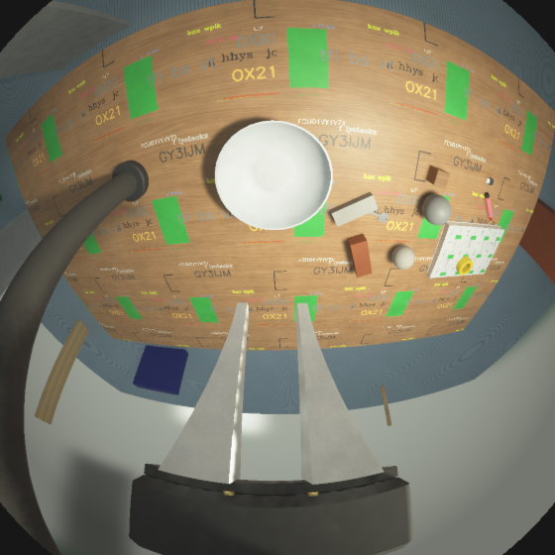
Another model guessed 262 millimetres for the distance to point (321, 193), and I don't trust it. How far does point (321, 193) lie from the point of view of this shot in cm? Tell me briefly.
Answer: In camera coordinates, point (321, 193) has a depth of 36.4 centimetres.
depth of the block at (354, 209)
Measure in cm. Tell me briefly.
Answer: Seen from the camera, the block at (354, 209) lies at a depth of 40.3 centimetres.
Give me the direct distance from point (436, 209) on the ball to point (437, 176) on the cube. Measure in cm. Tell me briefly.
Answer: The distance from point (436, 209) on the ball to point (437, 176) on the cube is 6.6 centimetres.
